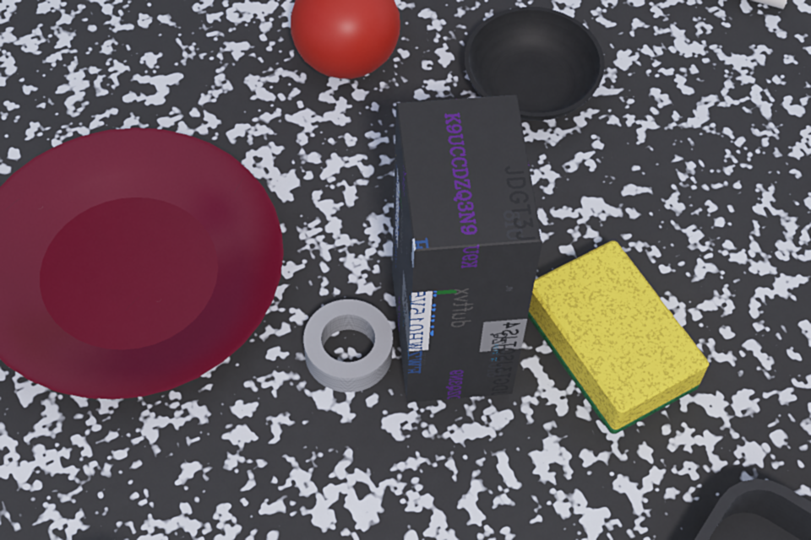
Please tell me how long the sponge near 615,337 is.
10 cm
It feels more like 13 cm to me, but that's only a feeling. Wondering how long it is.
10 cm
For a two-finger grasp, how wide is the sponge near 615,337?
7 cm
